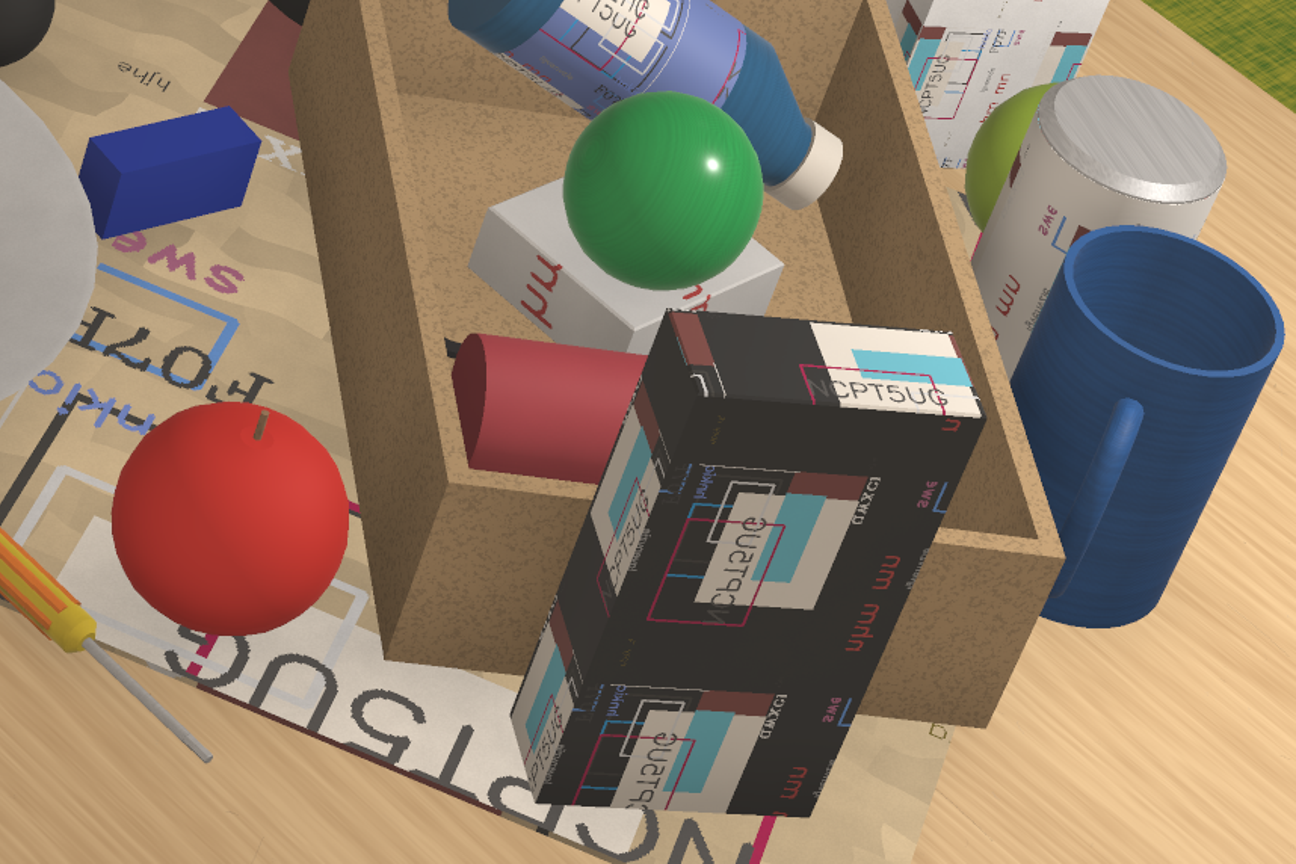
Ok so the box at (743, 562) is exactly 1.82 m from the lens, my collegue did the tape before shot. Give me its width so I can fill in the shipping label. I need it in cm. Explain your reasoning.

Depth = 182.0 cm, as given
Edge pixels: (589, 508), (894, 626)
Size in the image = √((894 - 589)² + (626 - 508)²) = 327 px
Focal length ≈ 4930 px
Actual size = depth · size in the image / focal length = 182.0 · 327 / 4930 = 12.1 cm
